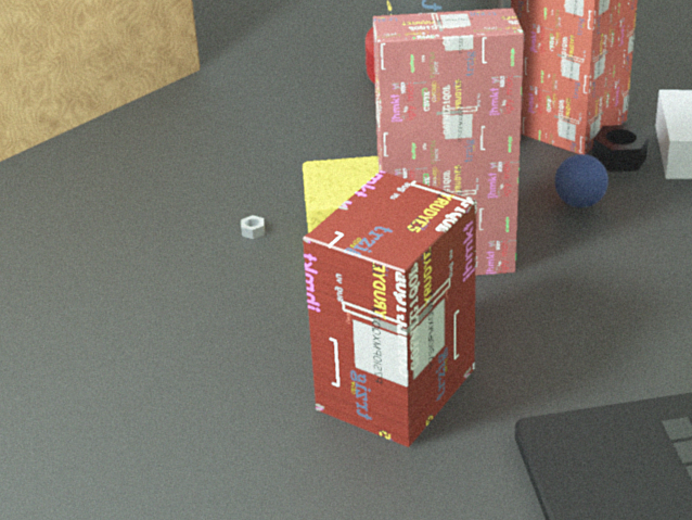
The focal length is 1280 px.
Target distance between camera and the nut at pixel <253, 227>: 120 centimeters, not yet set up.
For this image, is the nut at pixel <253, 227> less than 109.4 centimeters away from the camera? yes
